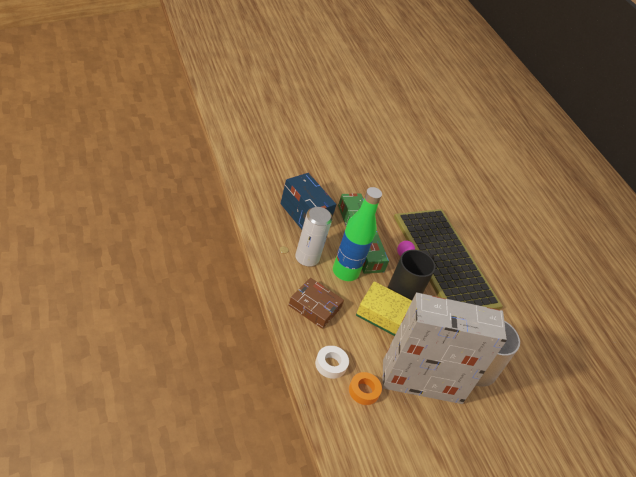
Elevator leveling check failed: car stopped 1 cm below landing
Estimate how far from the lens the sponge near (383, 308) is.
About 137 cm.
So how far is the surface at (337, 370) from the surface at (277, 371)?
About 104 cm.
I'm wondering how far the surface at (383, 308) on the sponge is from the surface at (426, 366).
About 18 cm.
